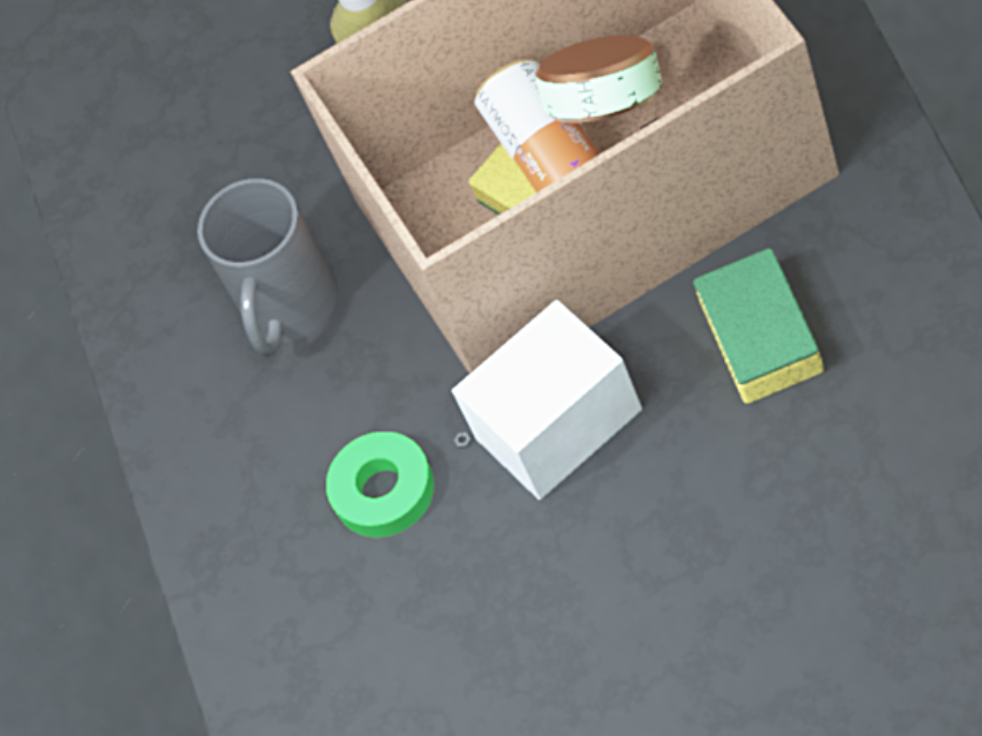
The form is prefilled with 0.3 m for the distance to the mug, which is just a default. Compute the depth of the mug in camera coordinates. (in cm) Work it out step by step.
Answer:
True size ≈ 11.9 cm
Edge pixels: (230, 187), (305, 334)
Apparent size = √((305 - 230)² + (334 - 187)²) = 165 px
Focal length ≈ 3180 px
Depth = focal length · true size / apparent size = 3180 · 11.9 / 165 = 229.3 cm
